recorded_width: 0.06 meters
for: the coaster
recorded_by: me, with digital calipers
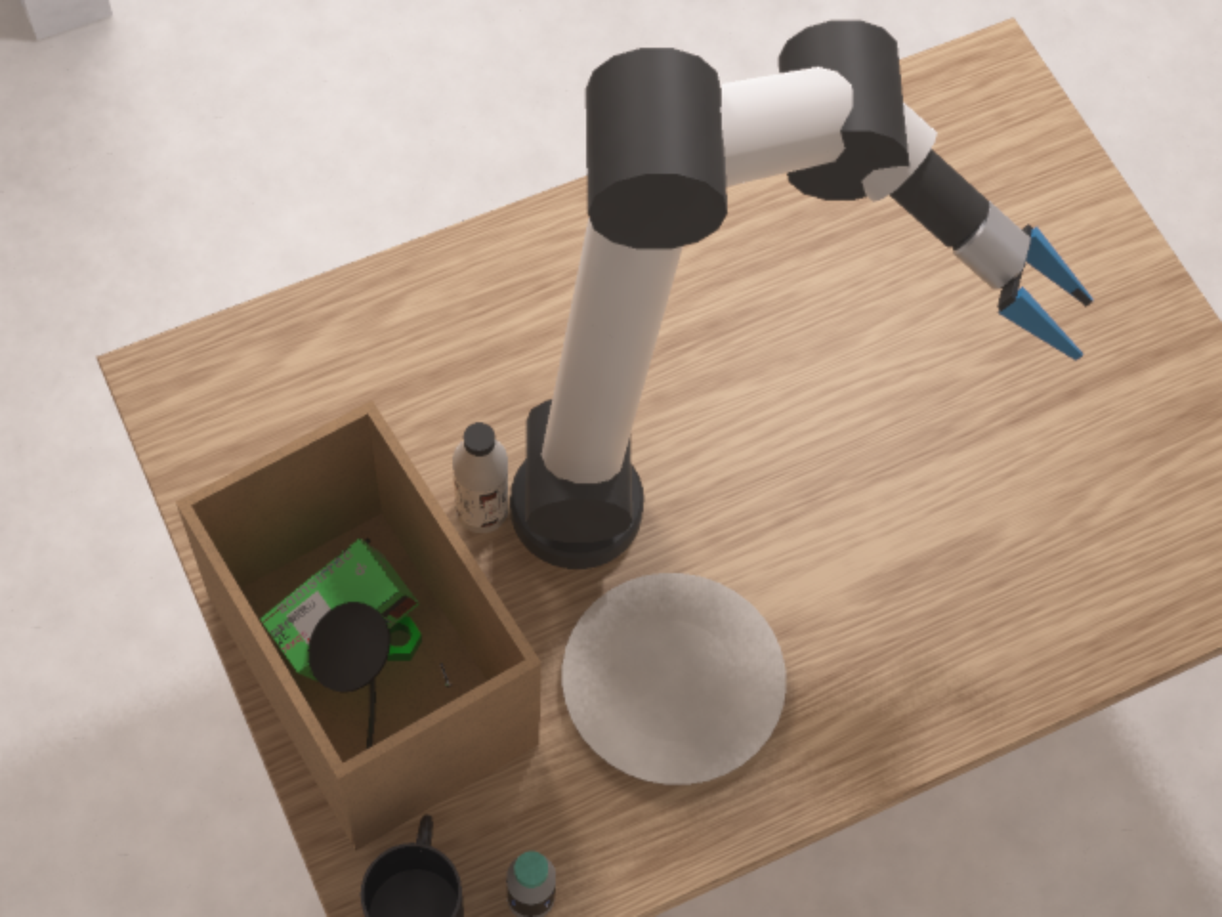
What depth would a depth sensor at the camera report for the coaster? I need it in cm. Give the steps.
Physical size ≈ 6.0 cm (your figure)
Edge pixels: (317, 678), (380, 615)
Apparent size = √((380 − 317)² + (678 − 615)²) = 89 px
Focal length ≈ 2060 px
Distance = focal length × physical size ÷ apparent size = 2060 × 6.0 ÷ 89 = 138.9 cm
